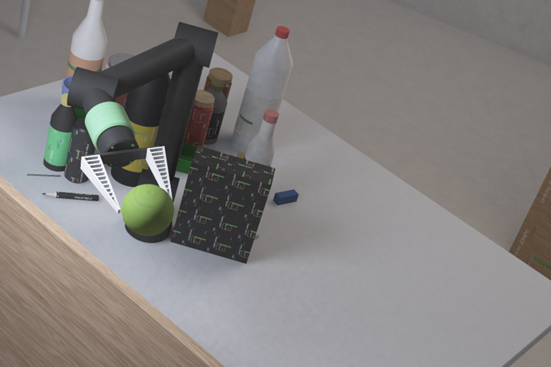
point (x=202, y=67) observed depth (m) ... 2
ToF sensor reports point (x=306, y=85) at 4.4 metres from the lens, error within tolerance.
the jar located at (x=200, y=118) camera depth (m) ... 2.4
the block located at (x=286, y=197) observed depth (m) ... 2.4
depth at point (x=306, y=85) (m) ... 4.4
